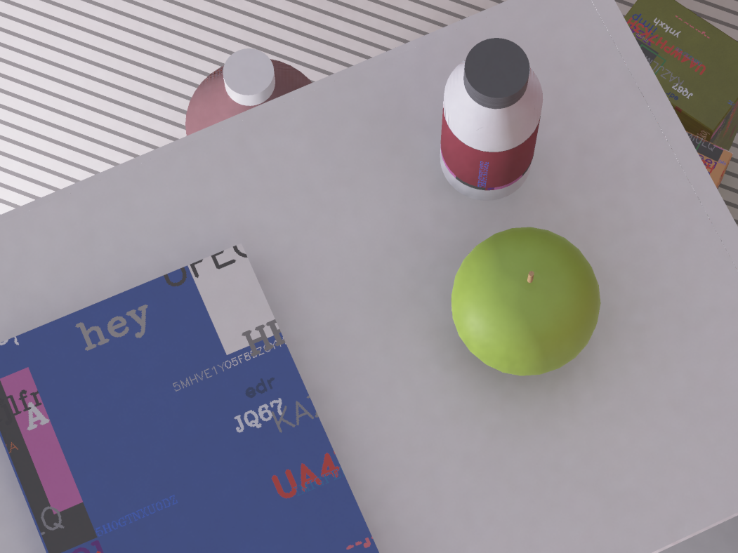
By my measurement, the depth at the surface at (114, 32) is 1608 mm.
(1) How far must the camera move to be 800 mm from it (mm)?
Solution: 808 mm
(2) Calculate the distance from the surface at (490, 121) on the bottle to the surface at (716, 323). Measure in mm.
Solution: 163 mm
